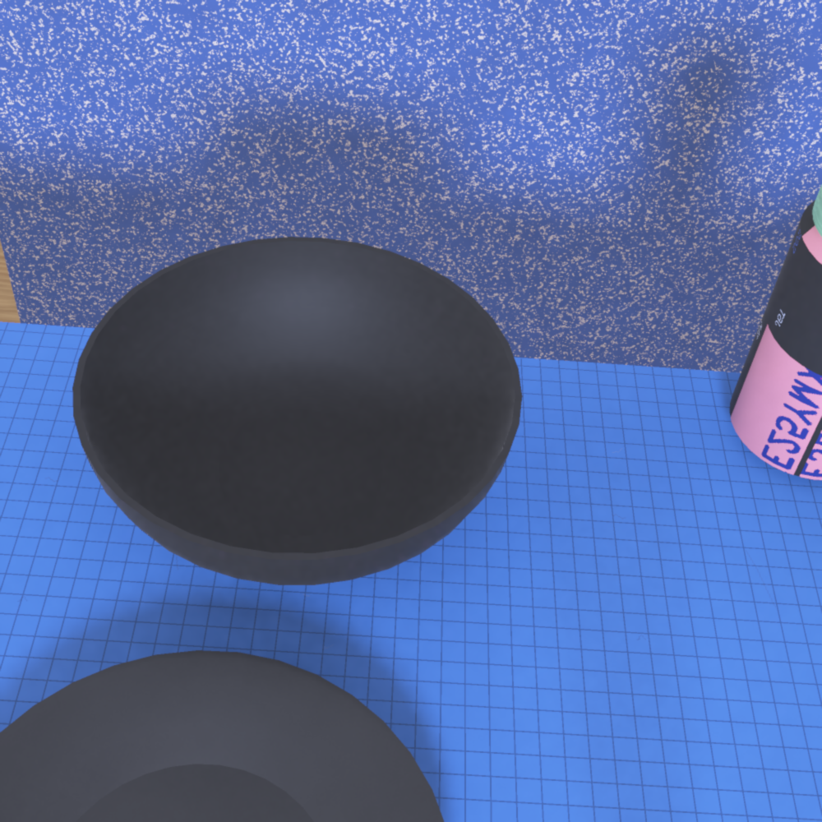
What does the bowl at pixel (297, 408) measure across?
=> 0.18 m
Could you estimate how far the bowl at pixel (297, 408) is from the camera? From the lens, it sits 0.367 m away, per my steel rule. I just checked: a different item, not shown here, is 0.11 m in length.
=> 0.367 m
